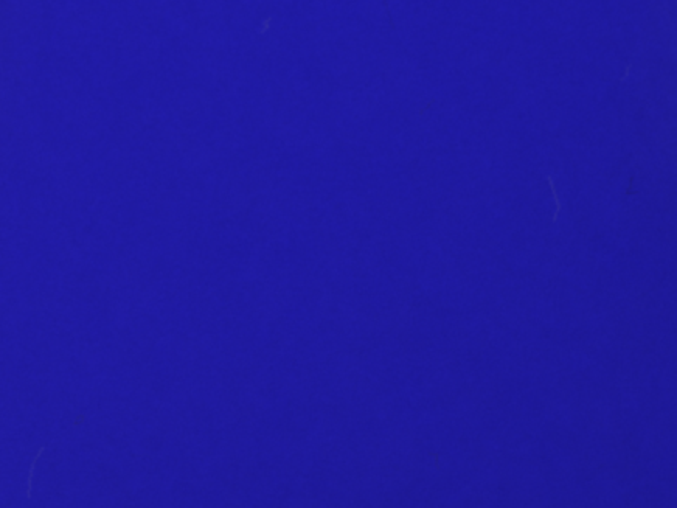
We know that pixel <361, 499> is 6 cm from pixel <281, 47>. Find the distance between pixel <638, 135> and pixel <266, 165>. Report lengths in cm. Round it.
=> 3 cm
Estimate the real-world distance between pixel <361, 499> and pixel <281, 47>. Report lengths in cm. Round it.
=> 6 cm
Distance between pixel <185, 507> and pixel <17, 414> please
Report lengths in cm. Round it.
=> 2 cm
